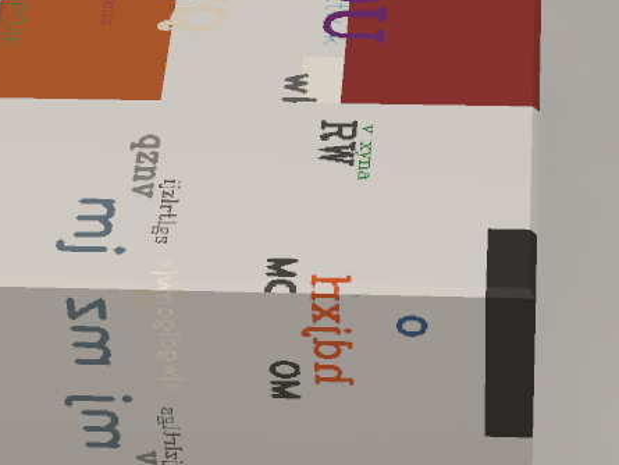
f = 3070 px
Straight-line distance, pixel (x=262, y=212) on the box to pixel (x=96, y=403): 3 cm.
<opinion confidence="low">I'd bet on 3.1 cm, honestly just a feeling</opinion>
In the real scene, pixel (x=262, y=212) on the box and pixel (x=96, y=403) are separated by 3 cm, point to point.
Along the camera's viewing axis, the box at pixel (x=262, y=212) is 34.8 cm out.
